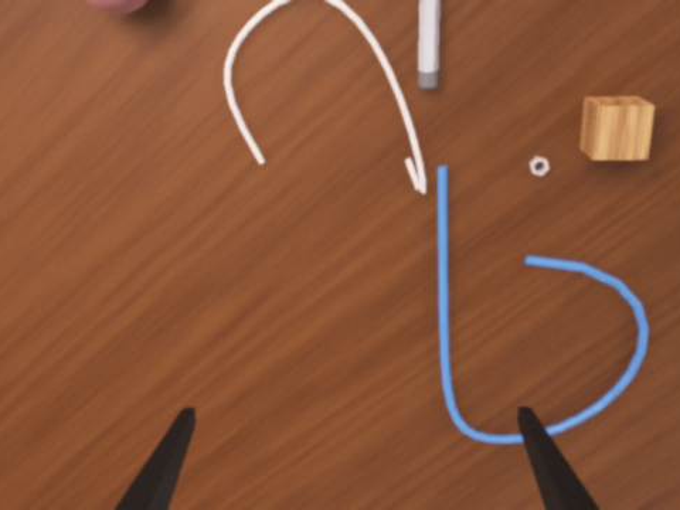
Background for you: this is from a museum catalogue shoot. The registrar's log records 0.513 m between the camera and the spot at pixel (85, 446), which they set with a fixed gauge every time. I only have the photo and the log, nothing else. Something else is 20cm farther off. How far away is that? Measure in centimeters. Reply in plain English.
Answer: Going by the figure you gave, it's 71.3cm.
